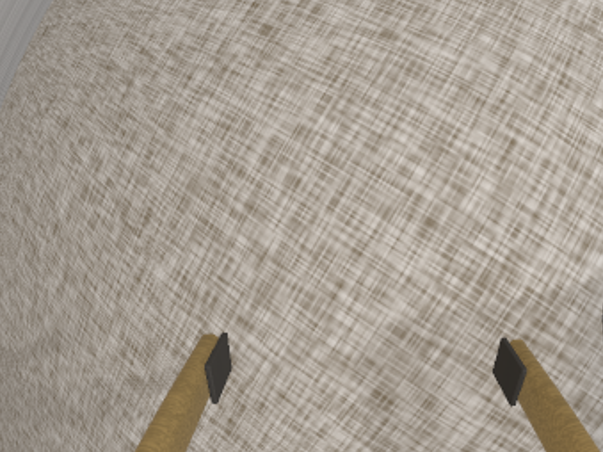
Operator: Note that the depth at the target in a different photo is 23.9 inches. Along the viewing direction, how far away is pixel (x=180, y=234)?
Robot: 10.3 inches
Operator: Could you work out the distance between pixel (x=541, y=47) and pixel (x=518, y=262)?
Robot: 5.2 inches
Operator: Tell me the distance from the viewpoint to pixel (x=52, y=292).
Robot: 12.7 inches
